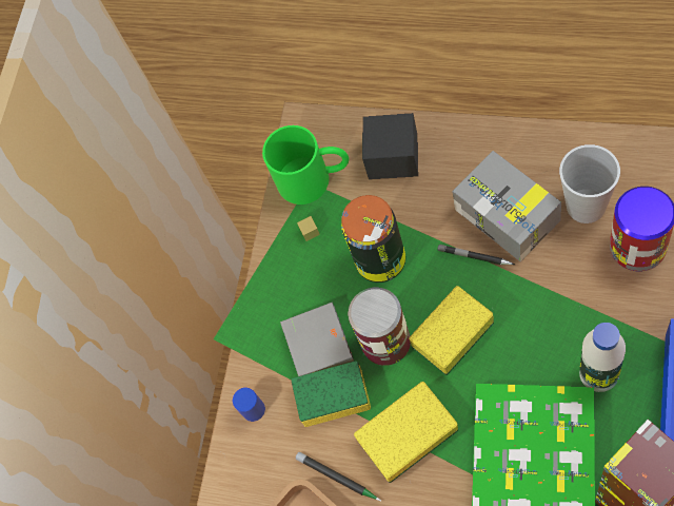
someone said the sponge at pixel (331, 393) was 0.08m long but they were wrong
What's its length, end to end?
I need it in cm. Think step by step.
Depth ≈ 139.6 cm
Edge pixels: (296, 403), (364, 384)
Size in the image = √((364 - 296)² + (403 - 384)²) = 71 px
Focal length ≈ 1090 px
Physical size = depth × size in the image / focal length = 139.6 × 71 / 1090 = 9.1 cm
